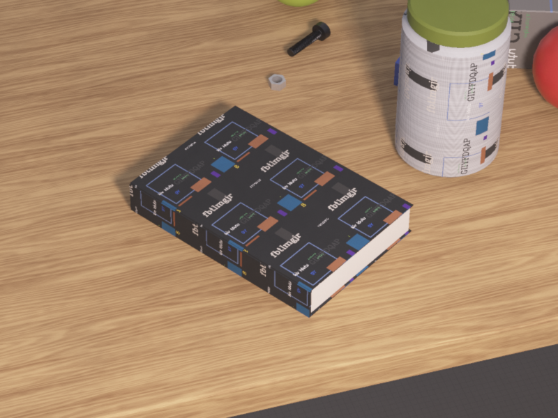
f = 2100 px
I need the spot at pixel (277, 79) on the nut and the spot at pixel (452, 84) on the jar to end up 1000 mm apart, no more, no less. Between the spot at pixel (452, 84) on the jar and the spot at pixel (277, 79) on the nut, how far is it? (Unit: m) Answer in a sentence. Measured in 3D, the distance from the spot at pixel (277, 79) on the nut to the spot at pixel (452, 84) on the jar is 0.2 m.
